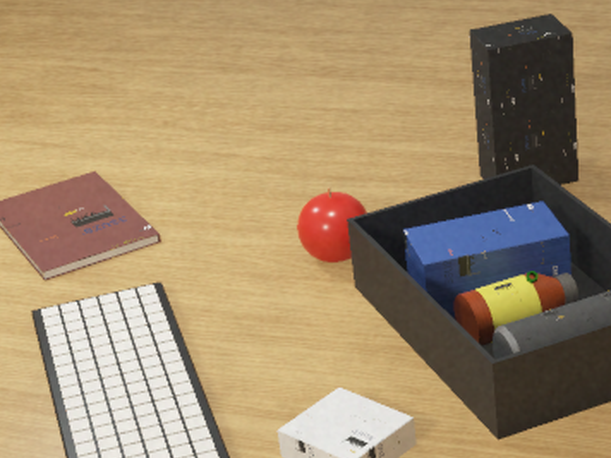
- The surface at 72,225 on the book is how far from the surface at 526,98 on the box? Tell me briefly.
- ~0.49 metres
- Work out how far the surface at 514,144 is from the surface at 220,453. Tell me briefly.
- About 0.53 metres apart.
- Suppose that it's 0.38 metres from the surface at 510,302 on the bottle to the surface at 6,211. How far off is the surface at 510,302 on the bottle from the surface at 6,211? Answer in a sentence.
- It comes to 0.38 metres.
